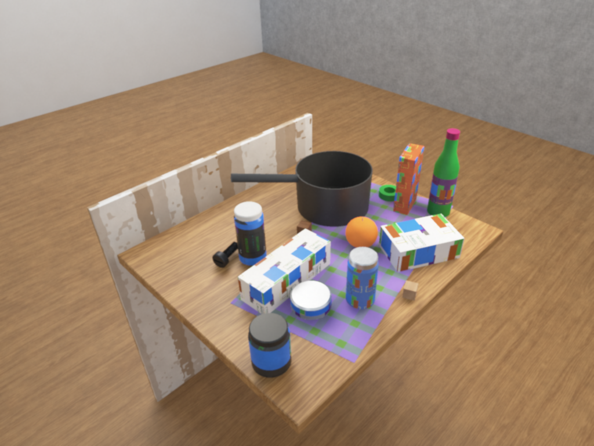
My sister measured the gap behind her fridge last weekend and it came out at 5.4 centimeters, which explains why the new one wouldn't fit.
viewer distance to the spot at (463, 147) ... 293.6 centimeters
